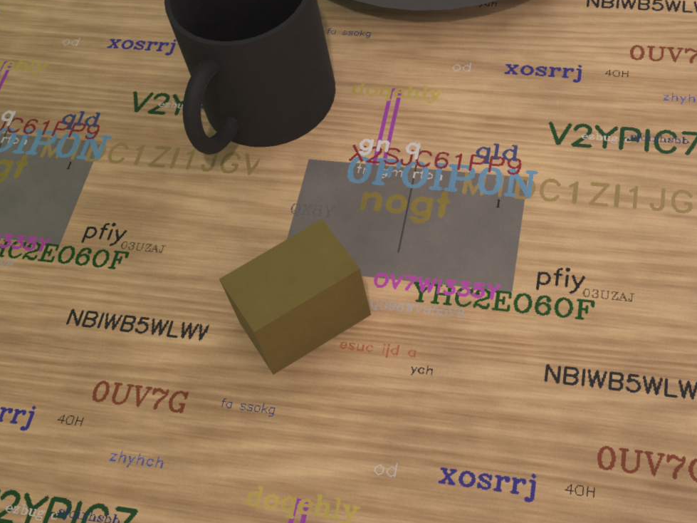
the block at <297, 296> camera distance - 522 mm
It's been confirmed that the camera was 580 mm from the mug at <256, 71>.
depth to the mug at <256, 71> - 580 mm
